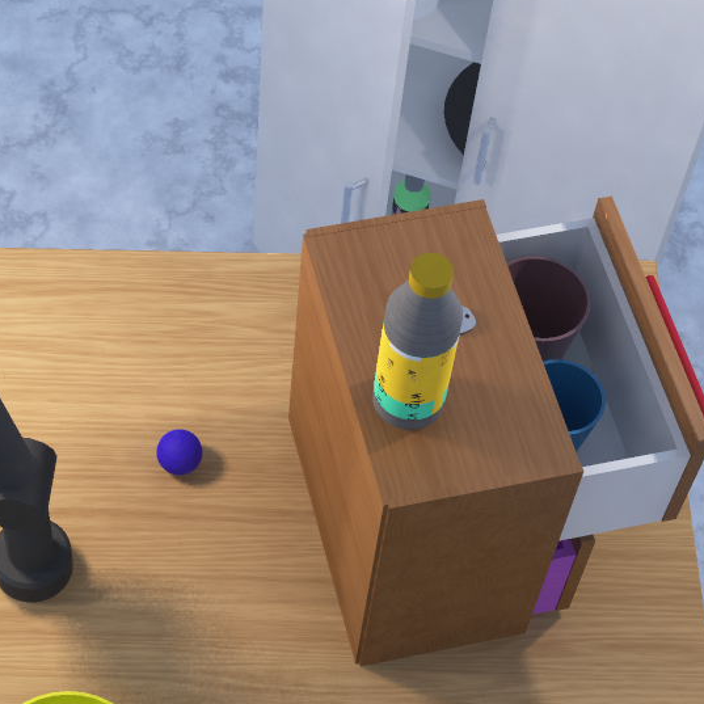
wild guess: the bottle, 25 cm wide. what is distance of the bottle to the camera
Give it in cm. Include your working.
Real span ≈ 5.3 cm
Opposite edges: (382, 333), (455, 348)
Span in the image = √((455 − 382)² + (348 − 333)²) = 75 px
Focal length ≈ 1840 px
Distance = focal length × real span ÷ span in the image = 1840 × 5.3 ÷ 75 = 130.0 cm
